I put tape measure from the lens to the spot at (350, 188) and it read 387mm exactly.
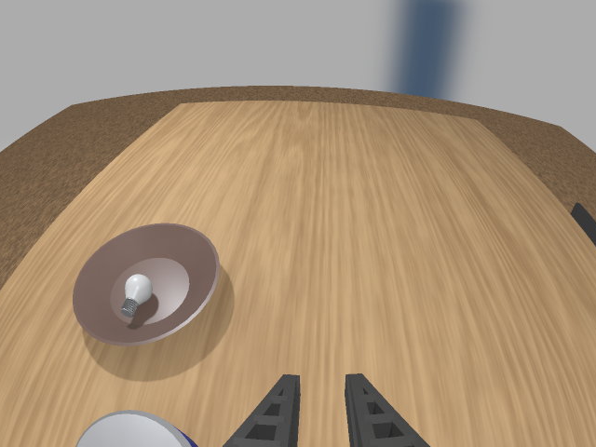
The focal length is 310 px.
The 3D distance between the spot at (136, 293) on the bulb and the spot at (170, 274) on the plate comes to 46mm.
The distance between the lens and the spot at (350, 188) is 387mm.
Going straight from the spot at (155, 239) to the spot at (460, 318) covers 295mm.
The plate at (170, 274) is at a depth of 265mm.
